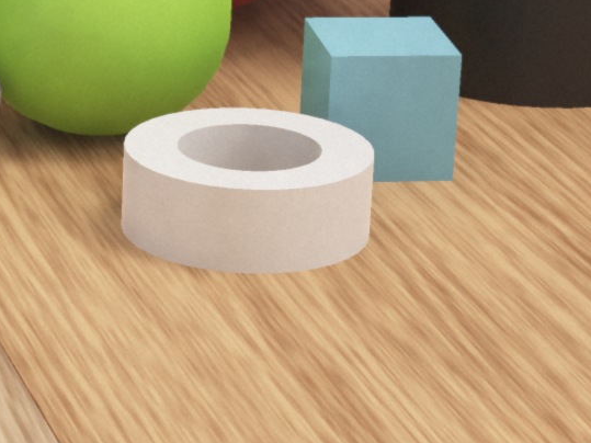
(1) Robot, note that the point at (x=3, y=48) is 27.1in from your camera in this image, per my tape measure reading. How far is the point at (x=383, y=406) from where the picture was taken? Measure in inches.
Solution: 22.5
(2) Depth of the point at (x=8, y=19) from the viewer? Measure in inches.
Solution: 27
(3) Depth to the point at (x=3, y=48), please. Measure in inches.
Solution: 27.1
